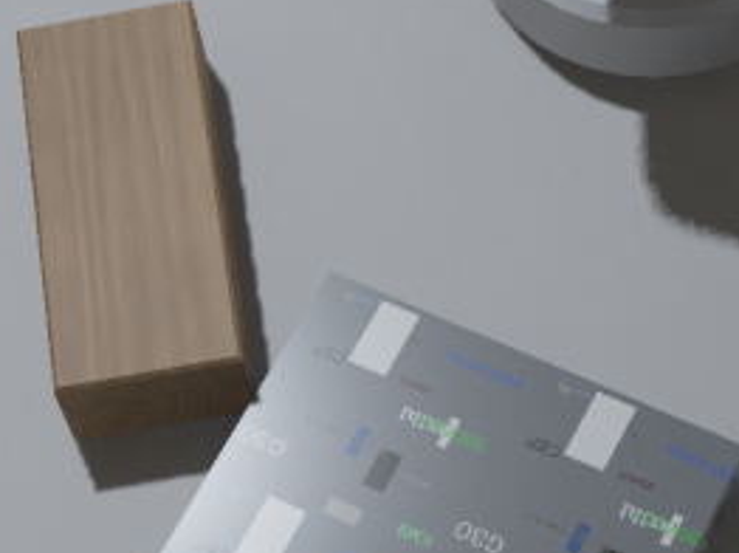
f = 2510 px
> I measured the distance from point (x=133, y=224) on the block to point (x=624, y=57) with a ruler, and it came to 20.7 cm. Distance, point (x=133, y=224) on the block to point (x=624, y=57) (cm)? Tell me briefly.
From what you told me, 20.7 cm.
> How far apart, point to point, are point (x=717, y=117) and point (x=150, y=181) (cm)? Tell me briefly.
Straight line: 22.7 cm.
